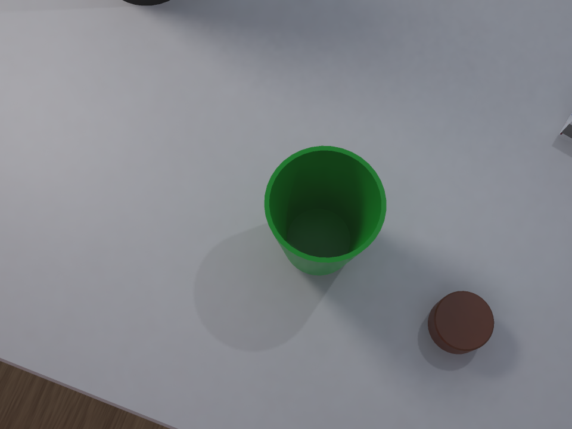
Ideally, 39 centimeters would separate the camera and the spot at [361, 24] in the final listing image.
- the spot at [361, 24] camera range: 56.7 centimeters.
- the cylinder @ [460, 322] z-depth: 47.8 centimeters.
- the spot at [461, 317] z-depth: 47.9 centimeters.
